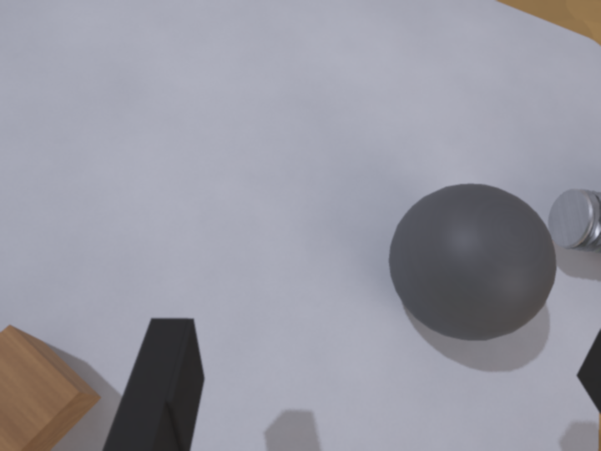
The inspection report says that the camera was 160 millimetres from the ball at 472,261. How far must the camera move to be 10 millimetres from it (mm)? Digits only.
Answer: 150
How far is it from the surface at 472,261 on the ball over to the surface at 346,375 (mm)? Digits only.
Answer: 75
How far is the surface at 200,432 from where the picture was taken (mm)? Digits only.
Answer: 177
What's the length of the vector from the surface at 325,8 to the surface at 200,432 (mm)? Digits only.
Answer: 246
